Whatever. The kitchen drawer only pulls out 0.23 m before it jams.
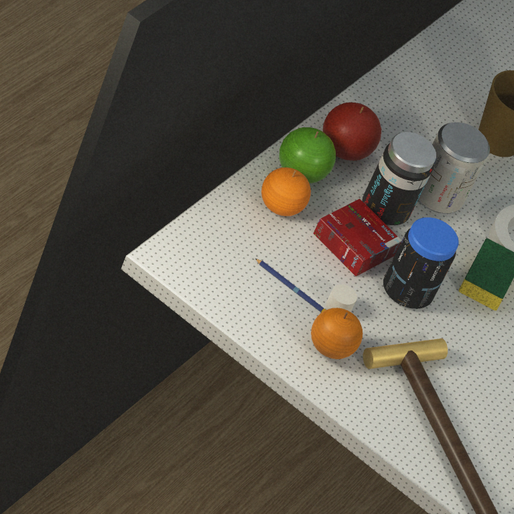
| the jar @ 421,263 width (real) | 0.07 m |
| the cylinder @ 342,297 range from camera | 3.42 m |
